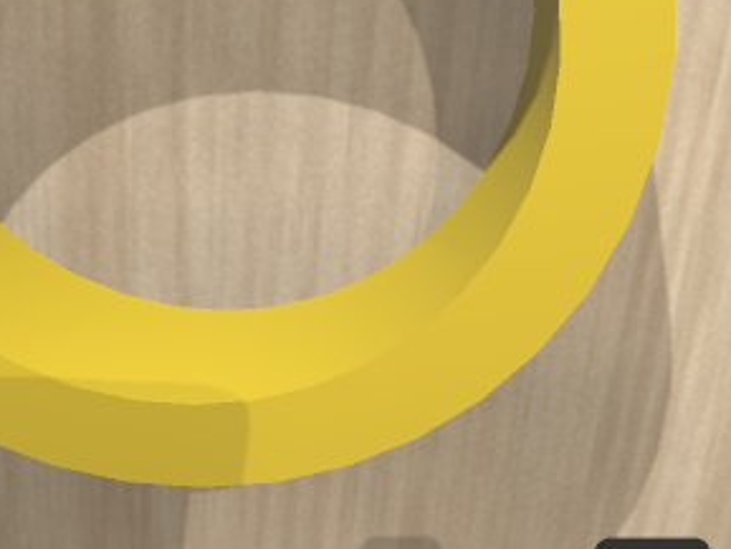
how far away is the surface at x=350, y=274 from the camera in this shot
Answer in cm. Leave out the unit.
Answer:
14.1
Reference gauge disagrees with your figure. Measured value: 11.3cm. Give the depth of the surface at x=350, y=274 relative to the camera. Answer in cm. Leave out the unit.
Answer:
11.3
